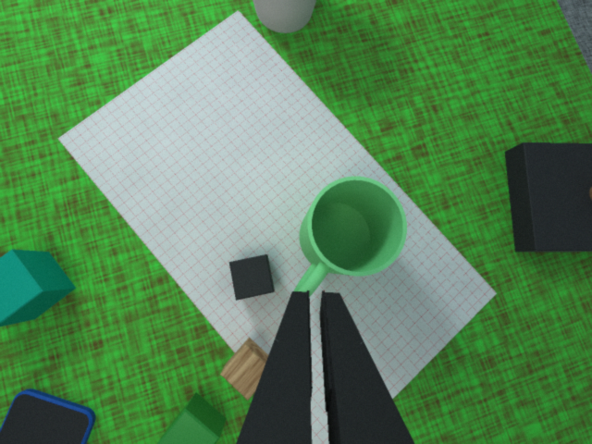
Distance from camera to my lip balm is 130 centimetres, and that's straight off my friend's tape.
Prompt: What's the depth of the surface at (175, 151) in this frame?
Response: 31.7 centimetres

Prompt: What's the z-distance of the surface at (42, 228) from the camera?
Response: 30 centimetres

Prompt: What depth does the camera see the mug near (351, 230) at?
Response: 31.2 centimetres

